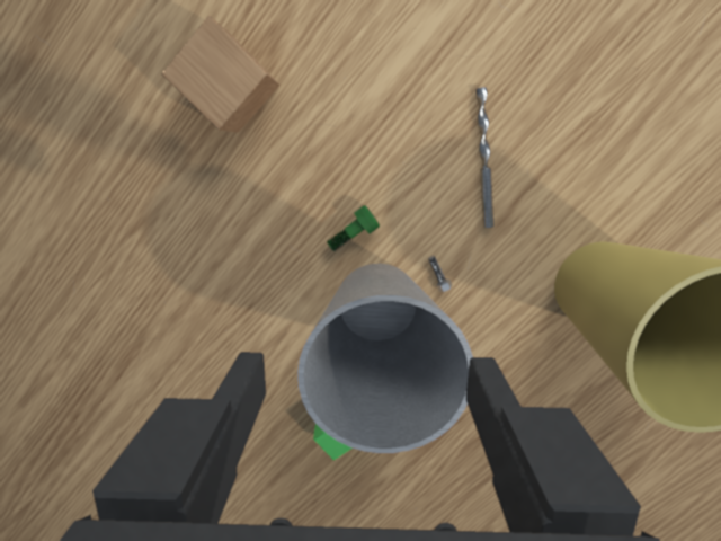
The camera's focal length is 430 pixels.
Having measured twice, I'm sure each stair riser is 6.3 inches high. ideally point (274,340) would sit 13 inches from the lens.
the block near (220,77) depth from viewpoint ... 9.5 inches
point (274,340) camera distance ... 13.1 inches
